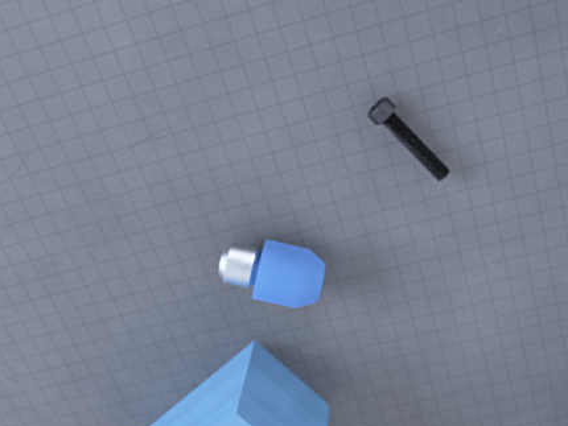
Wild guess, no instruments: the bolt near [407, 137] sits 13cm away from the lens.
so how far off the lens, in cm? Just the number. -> 23.4
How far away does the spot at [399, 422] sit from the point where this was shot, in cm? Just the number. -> 28.9
